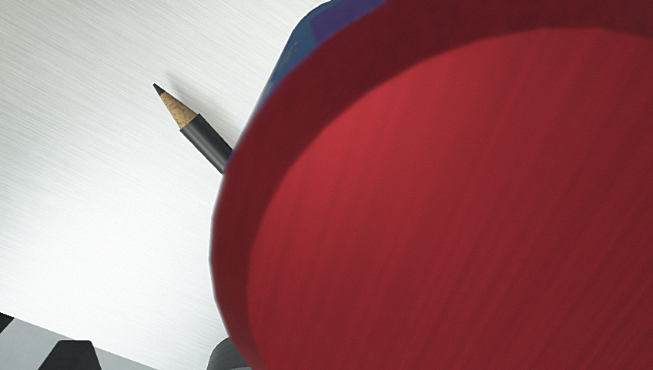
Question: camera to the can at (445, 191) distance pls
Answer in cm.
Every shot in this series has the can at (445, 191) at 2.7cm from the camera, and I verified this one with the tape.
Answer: 2.7cm

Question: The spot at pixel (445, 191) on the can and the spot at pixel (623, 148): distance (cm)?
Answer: Roughly 1.2cm

